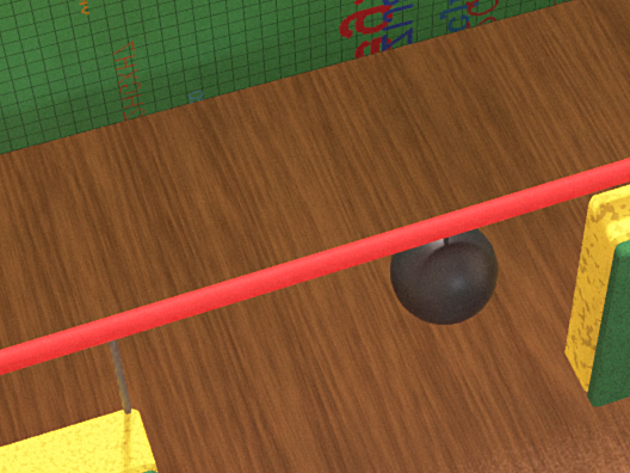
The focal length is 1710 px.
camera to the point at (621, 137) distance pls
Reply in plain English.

The scene depth at the point at (621, 137) is 799 mm.

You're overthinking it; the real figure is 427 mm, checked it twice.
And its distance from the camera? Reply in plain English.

The z-distance from the camera to the point at (621, 137) is 427 mm.

